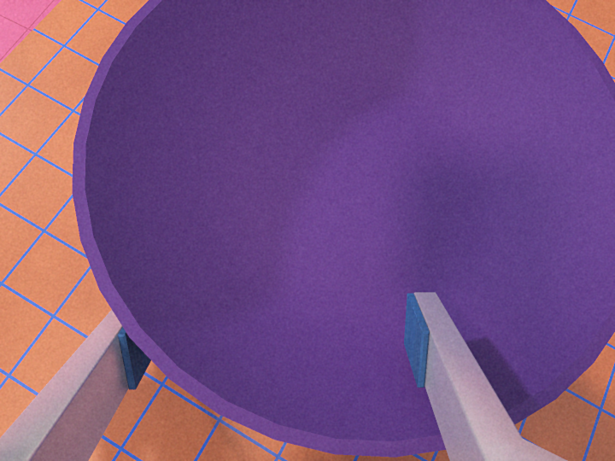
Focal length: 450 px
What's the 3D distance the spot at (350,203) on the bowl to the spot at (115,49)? 7.9 cm
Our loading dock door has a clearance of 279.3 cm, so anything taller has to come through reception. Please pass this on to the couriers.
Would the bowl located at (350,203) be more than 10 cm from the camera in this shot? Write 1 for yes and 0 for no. 1
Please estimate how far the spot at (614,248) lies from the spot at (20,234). 16.6 cm
